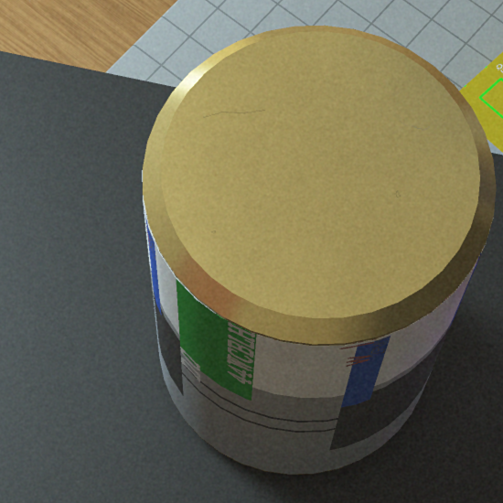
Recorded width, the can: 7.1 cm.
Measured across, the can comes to 7.1 cm.
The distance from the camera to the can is 29.8 cm.
